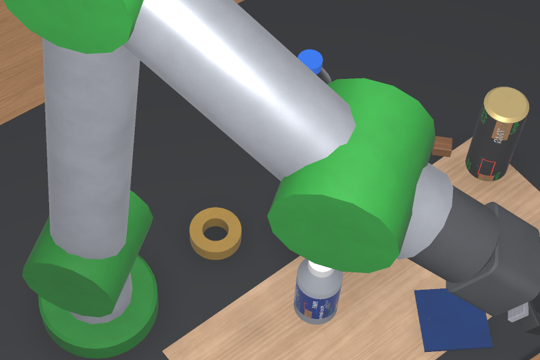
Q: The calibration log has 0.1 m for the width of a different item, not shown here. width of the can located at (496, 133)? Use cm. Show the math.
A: Depth ≈ 142.4 cm
Opposite edges: (475, 127), (517, 141)
Apparent size = √((517 − 475)² + (141 − 127)²) = 44 px
Focal length ≈ 1190 px
Actual size = depth × apparent size / focal length = 142.4 × 44 / 1190 = 5.3 cm
